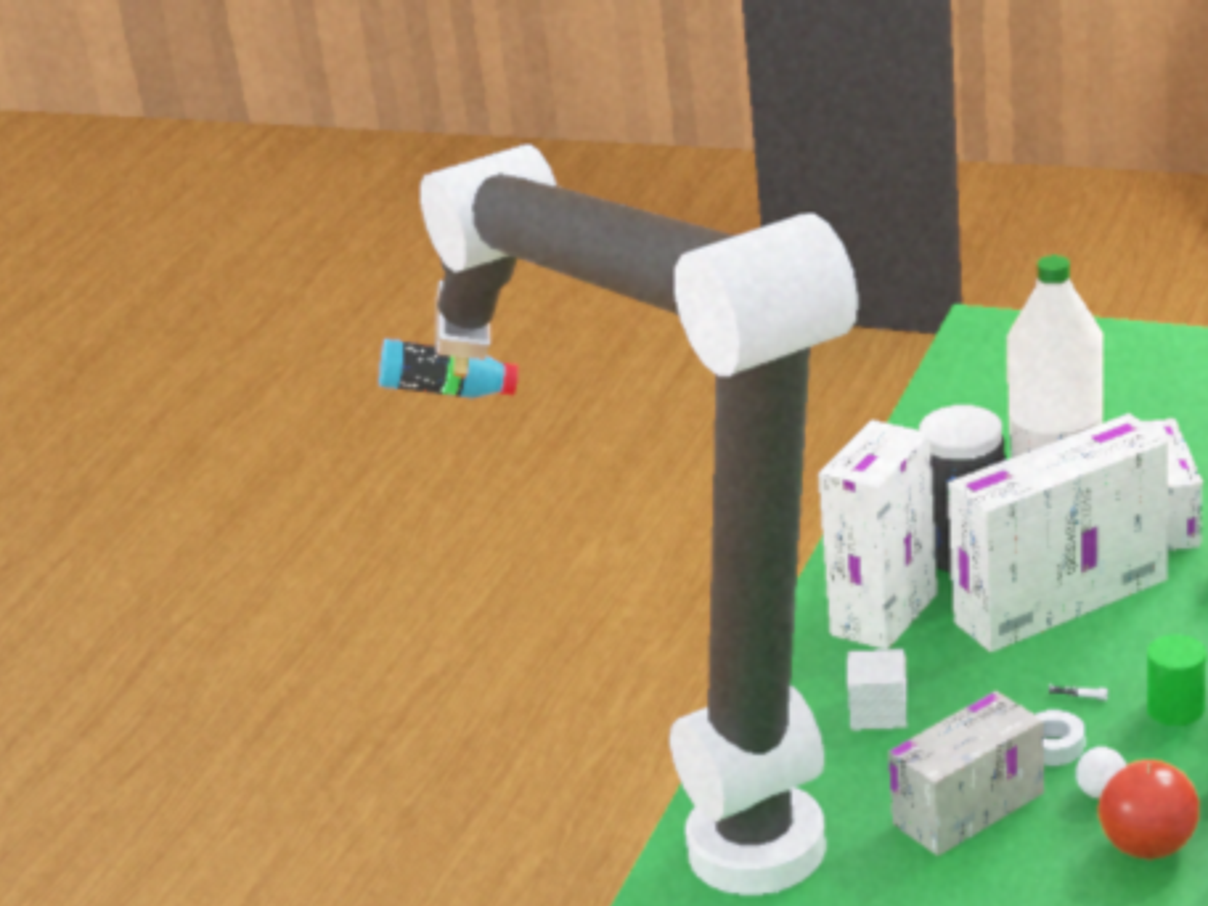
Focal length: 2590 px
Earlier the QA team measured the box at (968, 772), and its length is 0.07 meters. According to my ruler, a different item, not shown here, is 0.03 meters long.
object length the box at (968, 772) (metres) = 0.07
